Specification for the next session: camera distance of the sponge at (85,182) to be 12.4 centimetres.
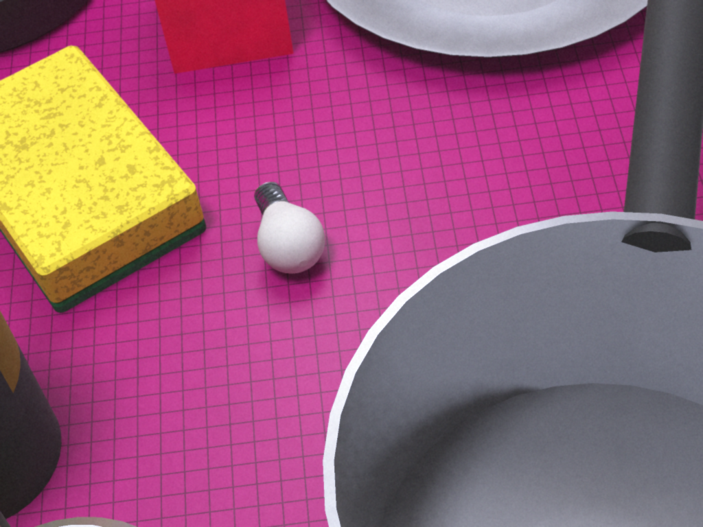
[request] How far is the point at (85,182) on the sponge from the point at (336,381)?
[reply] 13 centimetres
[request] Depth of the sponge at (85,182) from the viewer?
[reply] 50.5 centimetres
